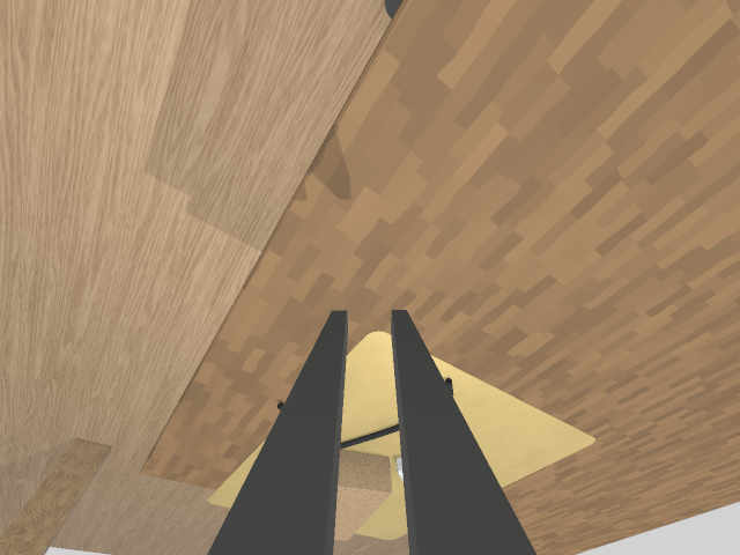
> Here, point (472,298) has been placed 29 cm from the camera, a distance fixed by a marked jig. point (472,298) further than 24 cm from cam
yes
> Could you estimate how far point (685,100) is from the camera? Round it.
approximately 20 cm
